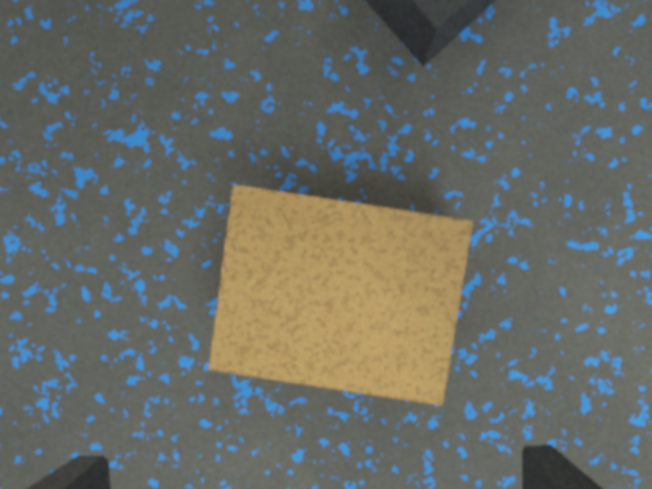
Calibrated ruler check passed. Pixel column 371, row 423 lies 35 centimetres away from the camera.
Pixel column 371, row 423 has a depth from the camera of 35 centimetres.
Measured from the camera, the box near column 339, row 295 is 27 centimetres away.
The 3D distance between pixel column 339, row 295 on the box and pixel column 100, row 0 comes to 24 centimetres.
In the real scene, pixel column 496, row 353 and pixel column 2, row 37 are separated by 37 centimetres, point to point.
